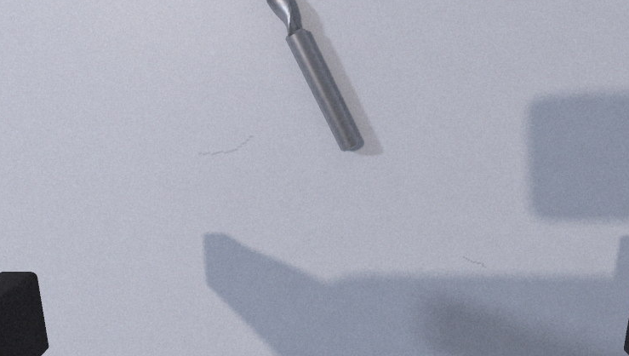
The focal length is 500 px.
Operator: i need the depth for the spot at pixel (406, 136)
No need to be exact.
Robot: 6 inches
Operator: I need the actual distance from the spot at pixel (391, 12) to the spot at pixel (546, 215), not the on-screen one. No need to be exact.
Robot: 3 inches
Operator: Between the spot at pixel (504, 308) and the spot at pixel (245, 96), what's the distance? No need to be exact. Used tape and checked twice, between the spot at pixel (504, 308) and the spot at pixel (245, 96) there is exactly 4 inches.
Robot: 4 inches
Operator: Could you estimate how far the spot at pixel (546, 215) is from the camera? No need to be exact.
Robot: 6 inches
